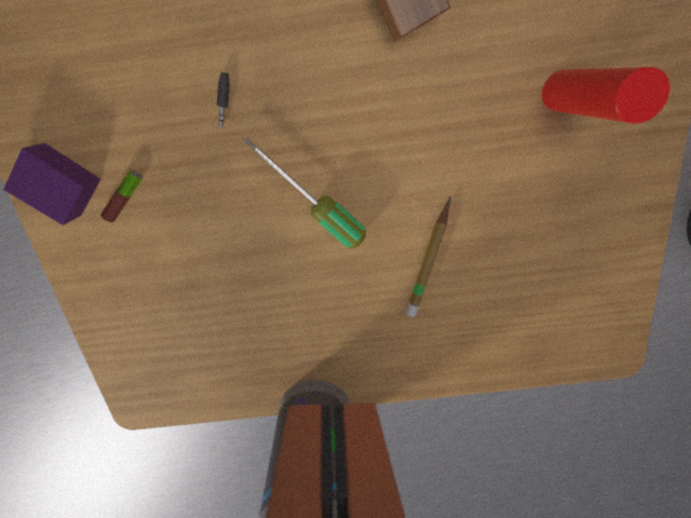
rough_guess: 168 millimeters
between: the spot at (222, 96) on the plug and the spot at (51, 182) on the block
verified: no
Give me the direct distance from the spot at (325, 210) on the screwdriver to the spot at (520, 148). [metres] 0.149 m
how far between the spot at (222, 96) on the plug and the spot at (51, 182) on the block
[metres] 0.133 m
